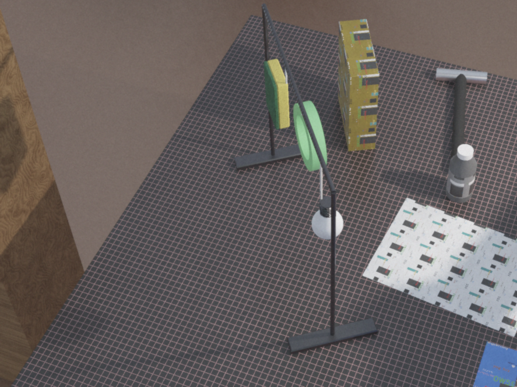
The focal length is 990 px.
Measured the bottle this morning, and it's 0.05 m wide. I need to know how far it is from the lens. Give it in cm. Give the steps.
True size = 5.0 cm (given)
Edges: (449, 171), (474, 175)
Apparent size = √((474 − 449)² + (175 − 171)²) = 25 px
Distance = focal length × true size ÷ apparent size = 990 × 5.0 ÷ 25 = 198.0 cm
